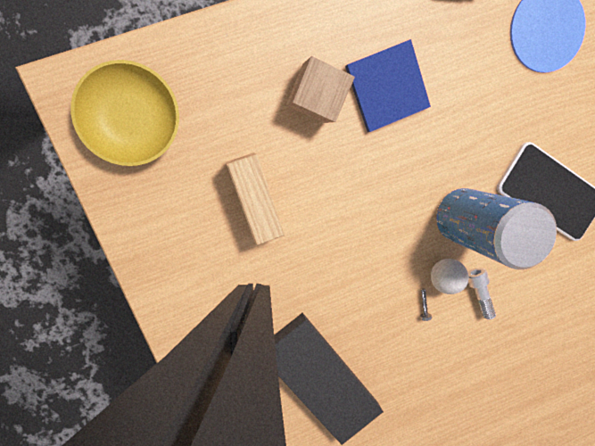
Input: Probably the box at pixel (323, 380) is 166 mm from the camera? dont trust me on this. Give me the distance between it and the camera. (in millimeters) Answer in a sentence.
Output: The z-distance from the camera to the box at pixel (323, 380) is 508 mm.
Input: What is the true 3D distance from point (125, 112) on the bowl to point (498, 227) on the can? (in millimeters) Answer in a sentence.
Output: Measured point to point, point (125, 112) on the bowl and point (498, 227) on the can are 380 mm apart.
